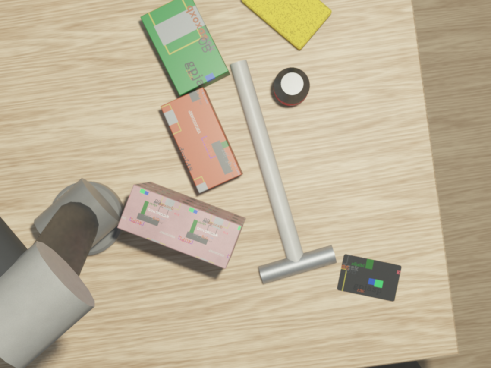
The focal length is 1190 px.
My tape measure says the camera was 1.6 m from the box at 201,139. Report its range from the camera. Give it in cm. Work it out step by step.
Distance from the camera = 160.0 cm, as given
Answer: 160.0 cm
